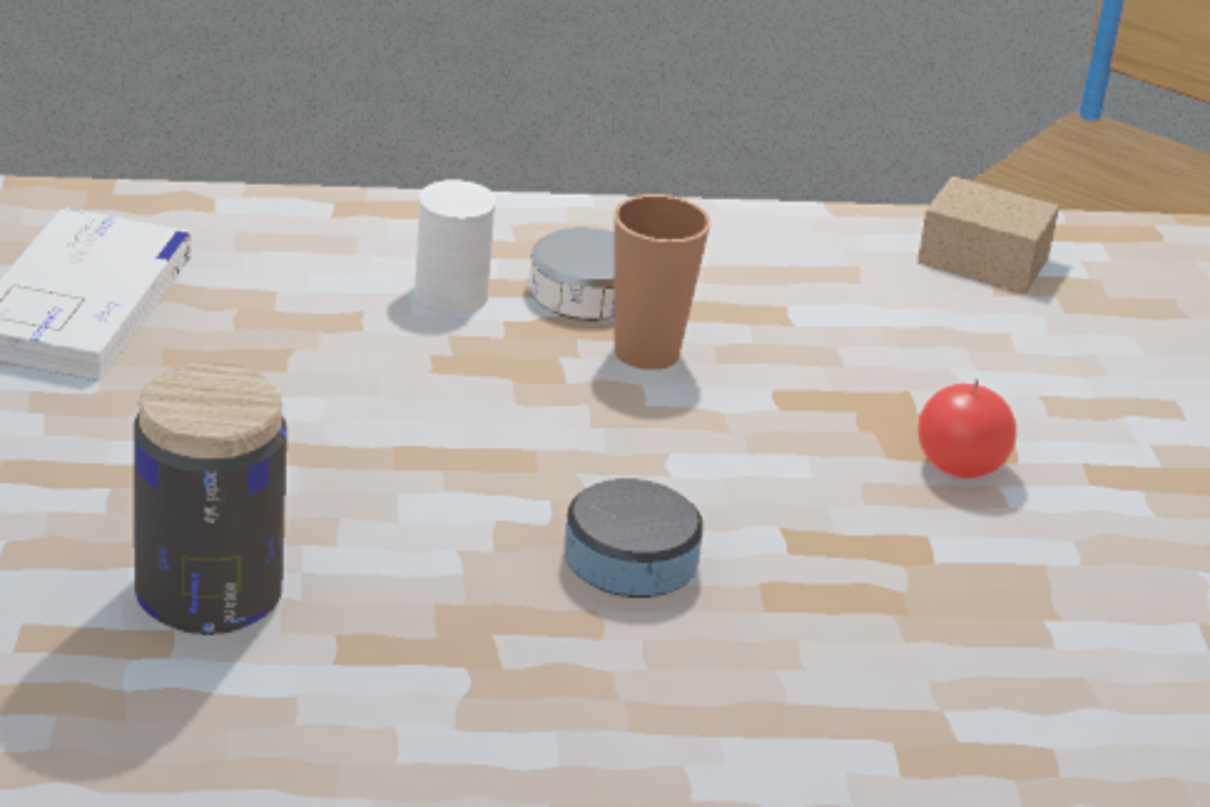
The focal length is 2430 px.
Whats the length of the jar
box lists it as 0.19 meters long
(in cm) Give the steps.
Actual size ≈ 19.0 cm, as given
Answer: 19.0 cm
